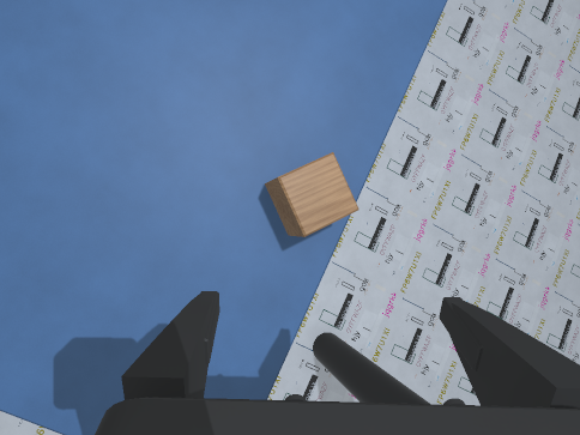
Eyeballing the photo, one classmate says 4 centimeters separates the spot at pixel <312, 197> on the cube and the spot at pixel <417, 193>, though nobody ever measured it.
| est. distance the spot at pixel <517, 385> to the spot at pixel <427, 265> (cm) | 125.5 |
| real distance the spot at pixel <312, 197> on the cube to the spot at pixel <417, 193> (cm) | 110.5 |
